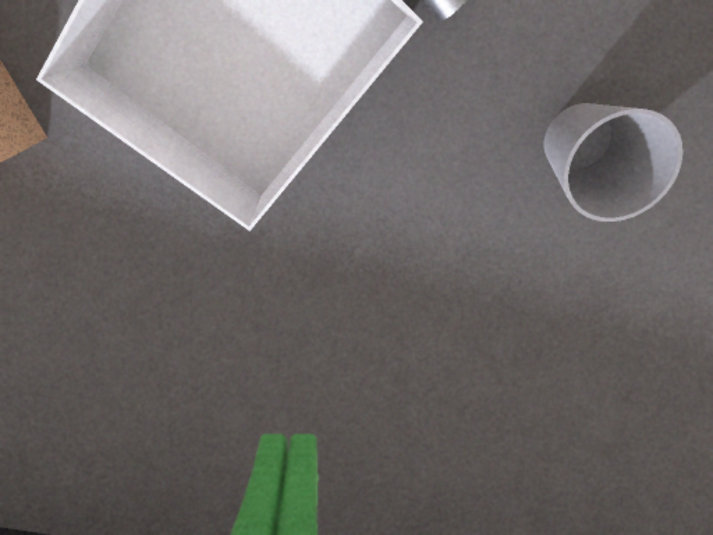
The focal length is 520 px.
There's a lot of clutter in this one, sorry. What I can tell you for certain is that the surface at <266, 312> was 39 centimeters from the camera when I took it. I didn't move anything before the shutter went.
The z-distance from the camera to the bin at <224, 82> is 30.8 centimeters.
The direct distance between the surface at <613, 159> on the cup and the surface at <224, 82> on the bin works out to 24.2 centimeters.
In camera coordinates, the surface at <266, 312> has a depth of 39 centimeters.
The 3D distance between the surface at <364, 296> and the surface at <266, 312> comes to 7.4 centimeters.
